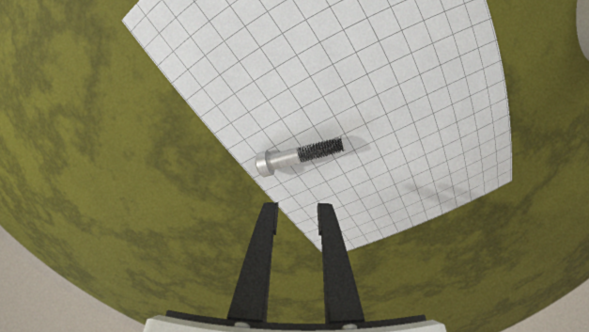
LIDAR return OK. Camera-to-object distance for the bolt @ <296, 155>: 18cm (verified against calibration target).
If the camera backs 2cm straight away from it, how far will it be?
20cm.
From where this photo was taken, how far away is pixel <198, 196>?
~23cm.
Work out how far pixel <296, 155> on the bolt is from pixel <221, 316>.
~38cm.
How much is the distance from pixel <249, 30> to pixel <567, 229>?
~50cm.
